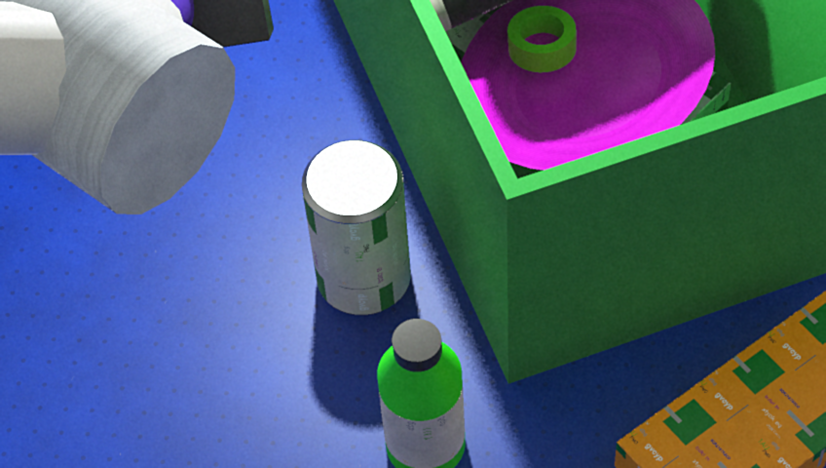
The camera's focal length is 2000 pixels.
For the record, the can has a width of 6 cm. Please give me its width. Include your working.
Real size ≈ 6.0 cm (from the question)
Answer: 6.0 cm
